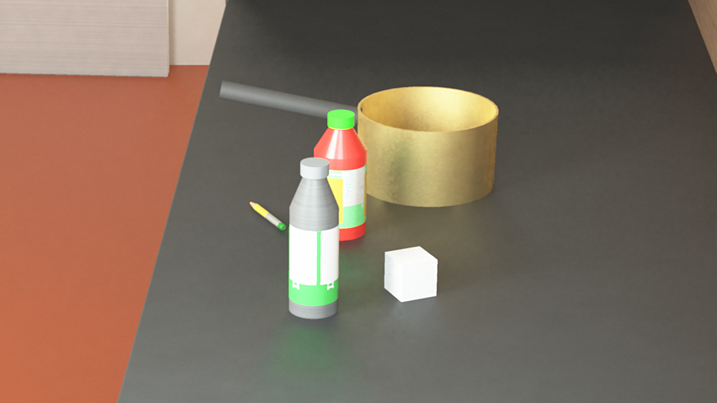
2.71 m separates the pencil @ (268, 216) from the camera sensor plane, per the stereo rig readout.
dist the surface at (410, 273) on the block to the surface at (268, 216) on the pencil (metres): 0.28
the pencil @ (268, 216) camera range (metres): 2.71
